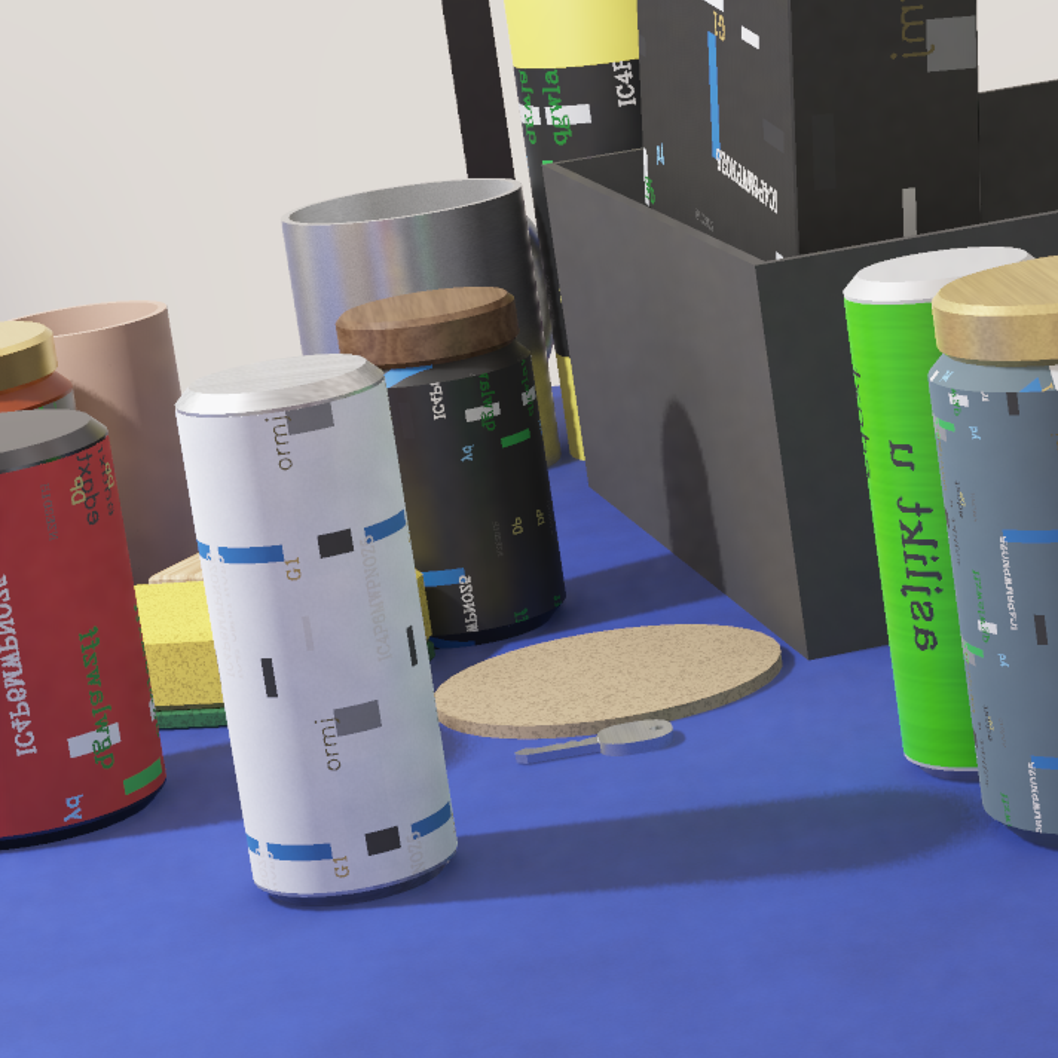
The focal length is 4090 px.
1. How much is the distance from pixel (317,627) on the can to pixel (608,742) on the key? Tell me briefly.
Estimated: 5.7 inches.
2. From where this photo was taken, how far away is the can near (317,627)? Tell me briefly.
It's roughly 40.1 inches from the lens.
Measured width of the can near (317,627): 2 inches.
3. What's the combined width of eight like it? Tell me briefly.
It works out to 16 inches.
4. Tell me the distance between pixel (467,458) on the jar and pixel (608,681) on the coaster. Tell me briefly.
Straight line: 3.9 inches.
